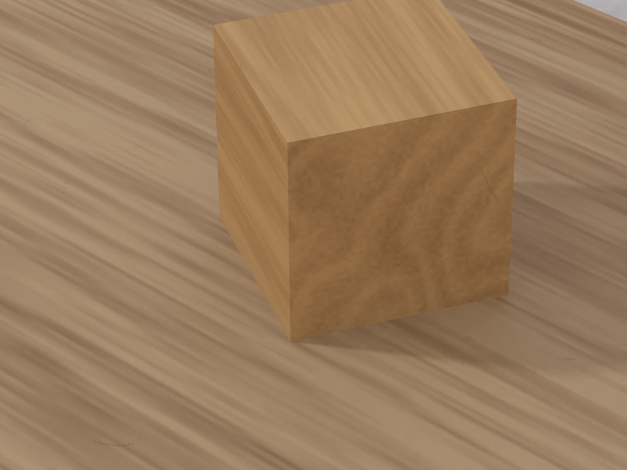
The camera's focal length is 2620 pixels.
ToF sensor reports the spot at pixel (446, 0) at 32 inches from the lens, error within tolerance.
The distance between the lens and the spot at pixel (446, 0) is 32 inches.
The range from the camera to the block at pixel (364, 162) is 25.4 inches.
